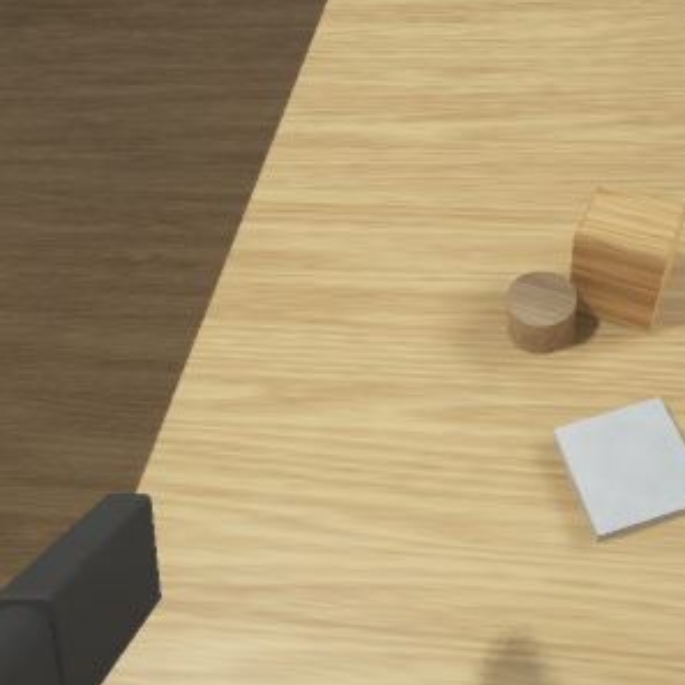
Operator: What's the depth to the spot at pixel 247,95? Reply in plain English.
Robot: Its depth is about 1.699 m.
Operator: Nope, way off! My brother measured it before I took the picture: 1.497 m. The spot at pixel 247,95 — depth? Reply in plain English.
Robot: 1.497 m.
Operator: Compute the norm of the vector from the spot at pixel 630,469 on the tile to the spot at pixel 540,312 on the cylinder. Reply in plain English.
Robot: 0.067 m
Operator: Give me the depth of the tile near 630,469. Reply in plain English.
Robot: It's 0.218 m away.
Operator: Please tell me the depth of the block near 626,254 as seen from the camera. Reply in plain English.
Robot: 0.227 m from the camera.
